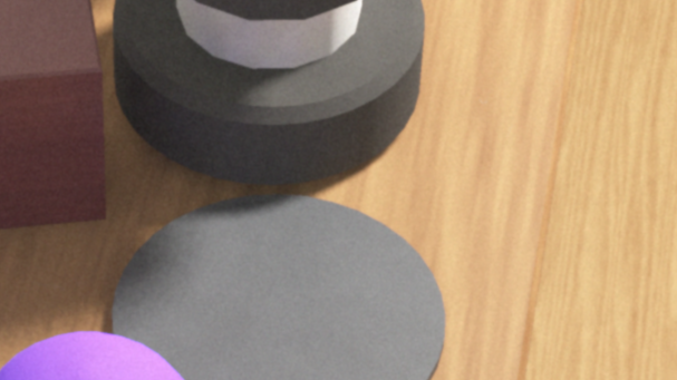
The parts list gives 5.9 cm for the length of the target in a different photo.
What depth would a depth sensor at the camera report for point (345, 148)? Maybe 90.7 cm.
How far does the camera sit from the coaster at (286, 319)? It's about 86.9 cm away.
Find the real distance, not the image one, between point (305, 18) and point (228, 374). About 11.2 cm.
